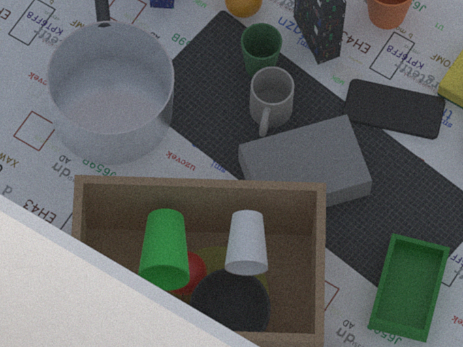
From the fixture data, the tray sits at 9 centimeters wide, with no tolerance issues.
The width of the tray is 9 centimeters.
